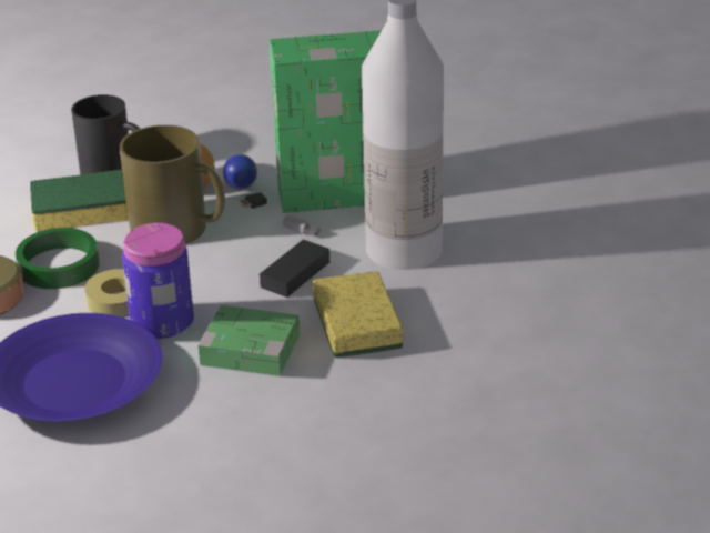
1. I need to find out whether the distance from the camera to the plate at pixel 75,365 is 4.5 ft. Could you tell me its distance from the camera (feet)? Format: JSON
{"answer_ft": 5.5}
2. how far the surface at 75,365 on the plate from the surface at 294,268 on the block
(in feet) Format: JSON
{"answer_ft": 0.9}
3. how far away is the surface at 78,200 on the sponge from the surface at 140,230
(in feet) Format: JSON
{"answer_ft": 0.8}
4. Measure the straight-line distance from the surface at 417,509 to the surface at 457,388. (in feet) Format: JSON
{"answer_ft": 0.6}
